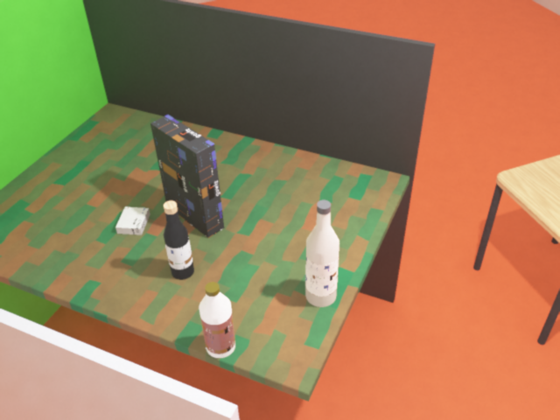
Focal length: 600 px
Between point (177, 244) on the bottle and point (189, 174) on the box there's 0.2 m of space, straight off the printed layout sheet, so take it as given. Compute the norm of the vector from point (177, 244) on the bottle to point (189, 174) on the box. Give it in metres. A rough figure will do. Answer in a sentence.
Between point (177, 244) on the bottle and point (189, 174) on the box, the distance is 0.2 m.

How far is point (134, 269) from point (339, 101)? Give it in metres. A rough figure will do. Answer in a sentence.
Between point (134, 269) and point (339, 101), the distance is 0.8 m.

